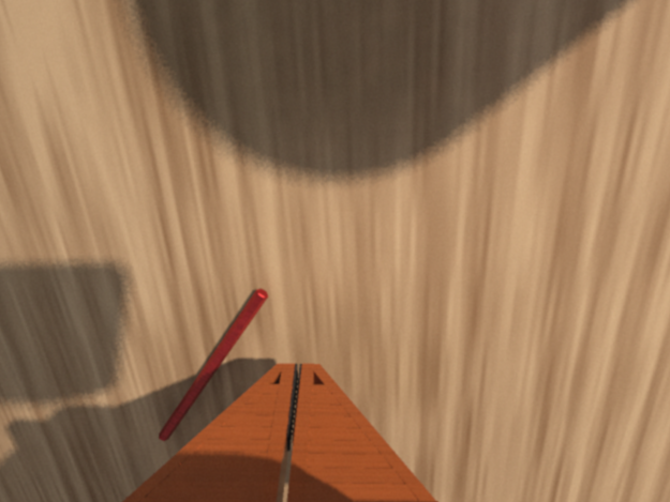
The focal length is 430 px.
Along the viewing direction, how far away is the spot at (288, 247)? 120 mm or so.
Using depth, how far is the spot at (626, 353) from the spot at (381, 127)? Approximately 93 mm.
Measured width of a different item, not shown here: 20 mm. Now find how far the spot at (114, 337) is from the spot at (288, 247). Roughly 69 mm.
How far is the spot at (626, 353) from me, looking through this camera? Roughly 121 mm from the viewpoint.
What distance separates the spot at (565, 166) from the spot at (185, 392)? Approximately 132 mm.
